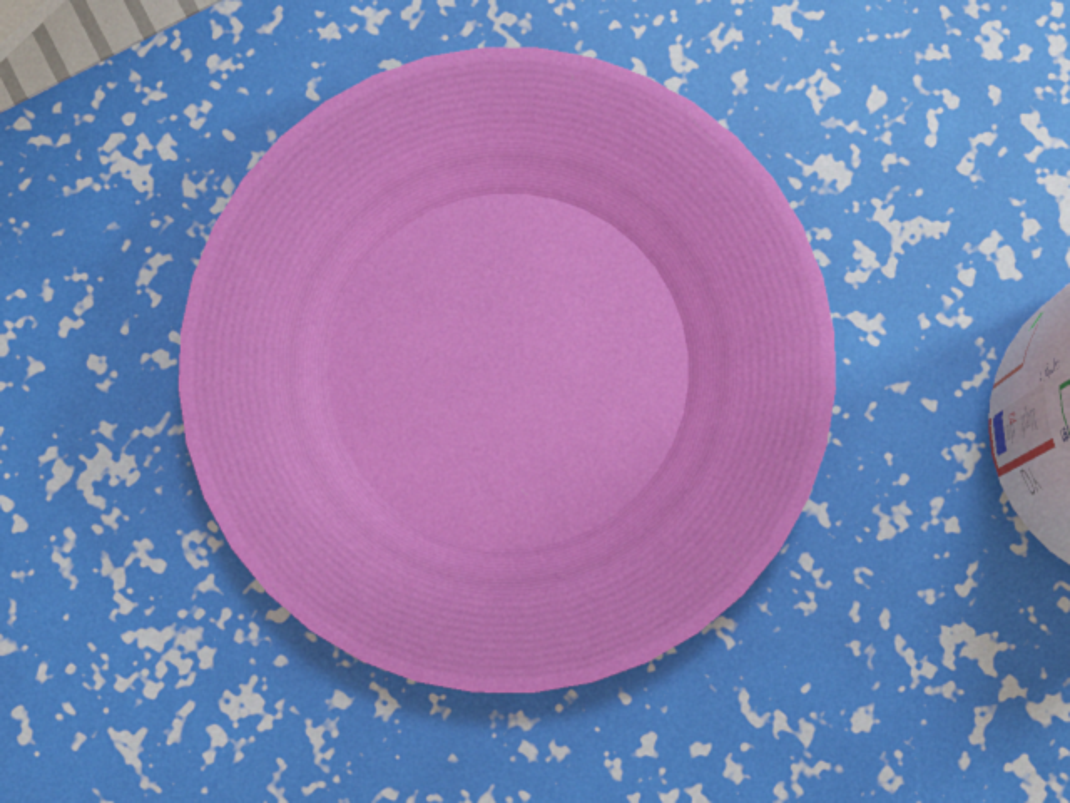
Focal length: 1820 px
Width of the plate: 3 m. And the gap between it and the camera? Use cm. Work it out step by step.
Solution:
3 m can't be right, so I'll go by the picture.
Real size ~ 16.0 cm
Endpoints: (179, 370), (835, 370)
Apparent size = 835 - 179 = 656 px
Distance from the camera = focal length * real size / apparent size = 1820 * 16.0 / 656 = 44.4 cm
